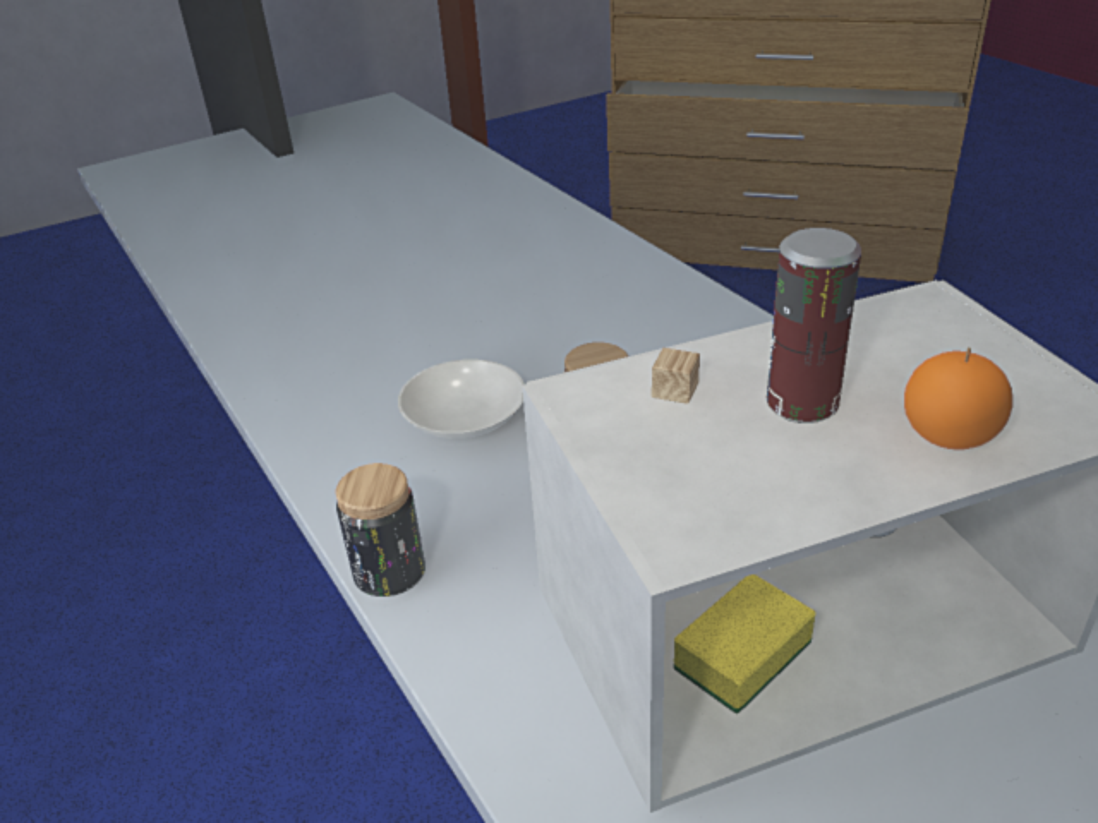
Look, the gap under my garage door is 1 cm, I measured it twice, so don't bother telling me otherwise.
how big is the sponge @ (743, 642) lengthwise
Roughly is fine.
11 cm
